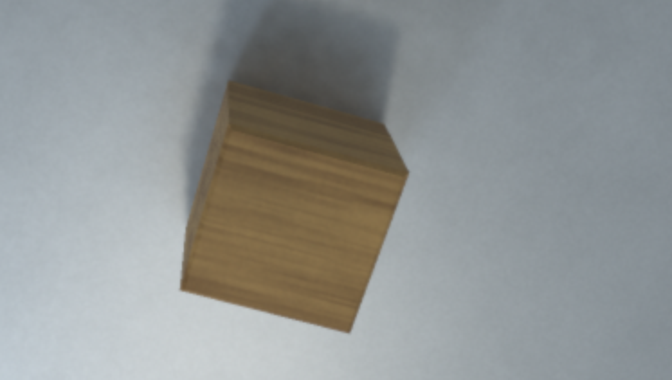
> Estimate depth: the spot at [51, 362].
I'd say 0.205 m.
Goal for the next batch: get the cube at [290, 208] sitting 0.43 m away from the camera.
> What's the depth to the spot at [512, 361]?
Roughly 0.215 m.
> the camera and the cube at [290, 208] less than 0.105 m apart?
no
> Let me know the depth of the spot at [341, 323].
The spot at [341, 323] sits about 0.175 m away.
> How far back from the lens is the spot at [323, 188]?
Approximately 0.167 m.
